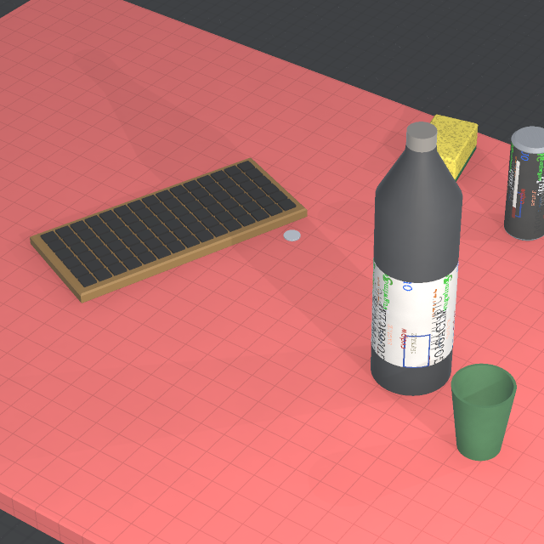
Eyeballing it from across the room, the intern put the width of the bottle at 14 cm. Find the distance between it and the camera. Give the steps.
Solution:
Real size ≈ 8.6 cm
Edge pixels: (373, 257), (458, 260)
Apparent size = sqrt((458 - 373)^2 + (260 - 257)^2) = 85 px
Focal length ≈ 1720 px
Depth = focal length * real size / apparent size = 1720 * 8.6 / 85 = 174.0 cm
